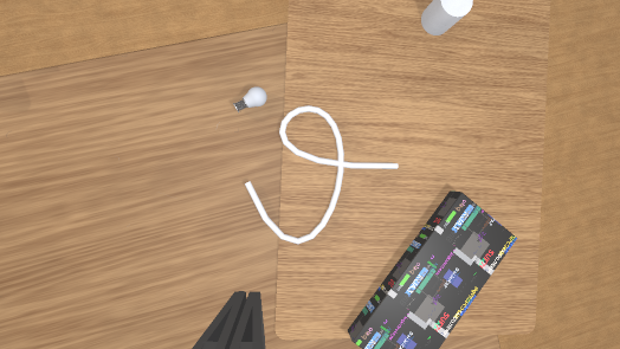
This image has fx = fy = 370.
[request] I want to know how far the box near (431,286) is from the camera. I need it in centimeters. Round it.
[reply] 39 centimeters
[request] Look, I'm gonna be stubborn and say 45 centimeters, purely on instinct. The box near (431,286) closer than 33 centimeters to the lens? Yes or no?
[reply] No
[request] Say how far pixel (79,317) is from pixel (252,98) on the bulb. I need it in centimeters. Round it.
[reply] 28 centimeters
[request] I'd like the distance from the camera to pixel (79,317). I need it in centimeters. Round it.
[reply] 39 centimeters
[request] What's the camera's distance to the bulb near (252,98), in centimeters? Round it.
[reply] 39 centimeters
